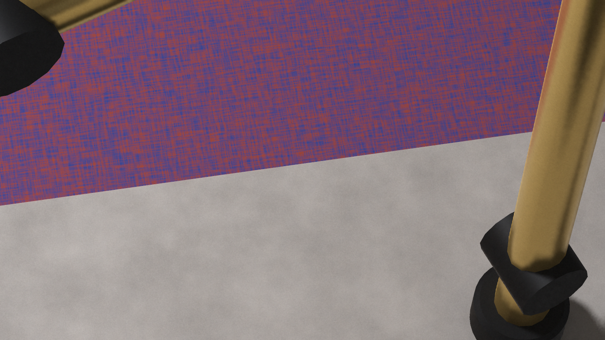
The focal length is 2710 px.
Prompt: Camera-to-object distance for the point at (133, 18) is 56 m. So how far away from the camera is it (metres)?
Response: About 2.79 m, going by the photo. Is 56 m a typo?

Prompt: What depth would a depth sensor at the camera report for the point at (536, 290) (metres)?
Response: Roughly 1.82 m.

